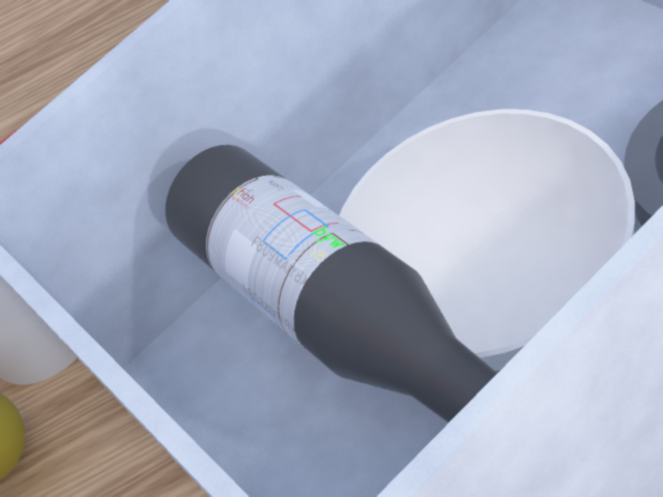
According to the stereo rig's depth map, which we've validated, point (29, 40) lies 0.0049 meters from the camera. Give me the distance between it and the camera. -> Roughly 0.951 meters. The 0.0049 meters figure must have the wrong number or unit.
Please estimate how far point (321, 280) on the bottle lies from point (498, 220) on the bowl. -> 0.164 meters
